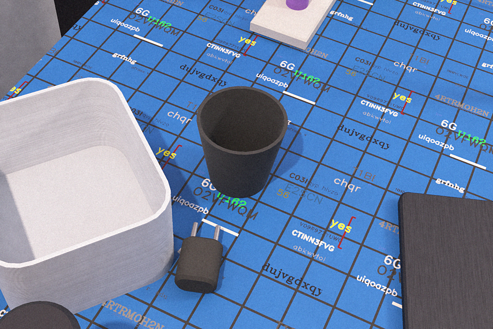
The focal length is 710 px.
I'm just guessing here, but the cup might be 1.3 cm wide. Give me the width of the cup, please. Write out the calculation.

Distance ≈ 58.6 cm
Opposite edges: (203, 150), (286, 130)
Apparent size = sqrt((286 - 203)^2 + (150 - 130)^2) = 85 px
Physical size = distance * apparent size / focal length = 58.6 * 85 / 710 = 7.0 cm
